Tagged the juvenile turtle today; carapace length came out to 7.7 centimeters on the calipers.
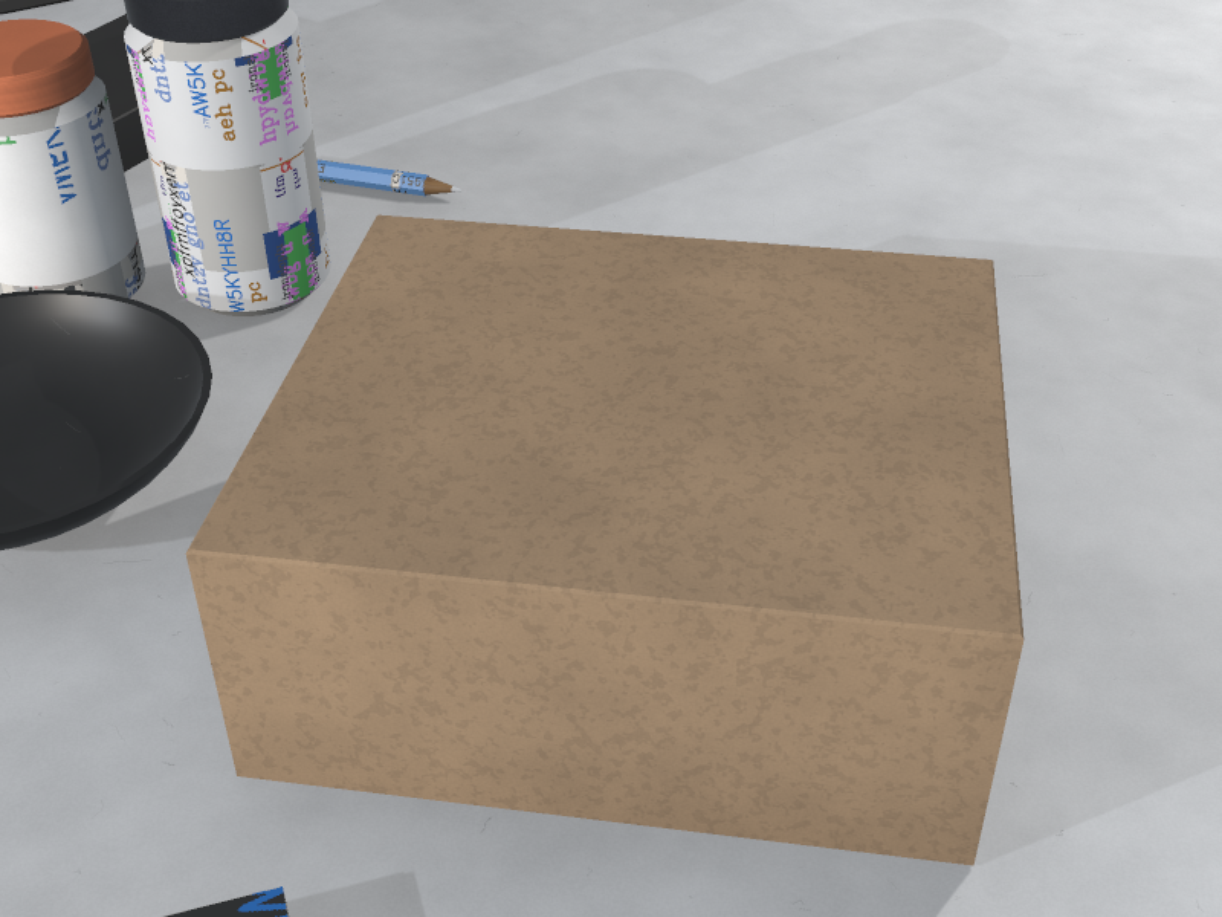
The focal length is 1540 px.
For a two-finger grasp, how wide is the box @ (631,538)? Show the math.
Distance: about 37.9 cm
Edges: (233, 472), (1017, 567)
Span in the image = sqrt((1017 - 233)^2 + (567 - 472)^2) = 790 px
True span = distance * span in the image / focal length = 37.9 * 790 / 1540 = 19.4 cm
